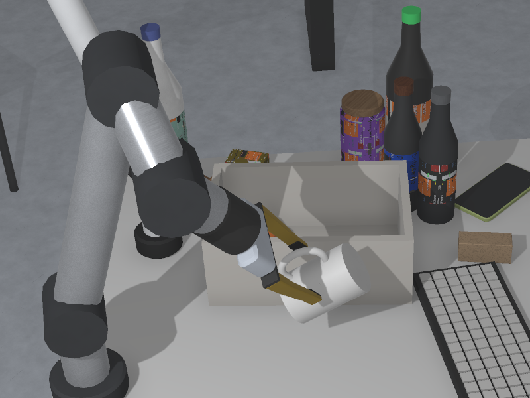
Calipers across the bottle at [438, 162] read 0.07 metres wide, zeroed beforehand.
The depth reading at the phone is 2.11 metres.
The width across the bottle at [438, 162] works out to 0.07 metres.
